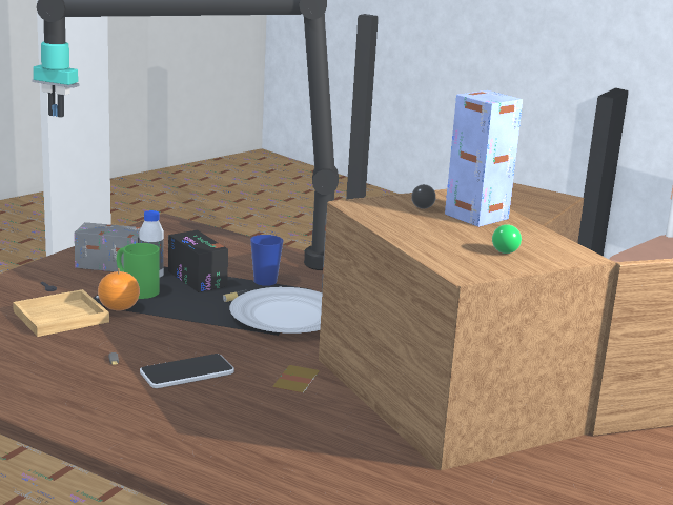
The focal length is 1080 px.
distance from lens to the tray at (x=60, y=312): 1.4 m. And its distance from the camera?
You said it's 1.4 m.

